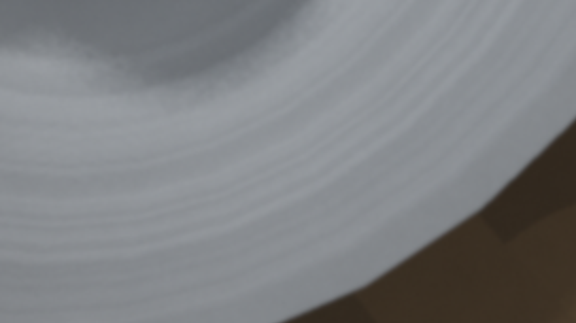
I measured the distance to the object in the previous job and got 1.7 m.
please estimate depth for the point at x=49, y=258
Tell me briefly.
Approximately 0.1 m.

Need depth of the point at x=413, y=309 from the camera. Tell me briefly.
0.122 m or so.

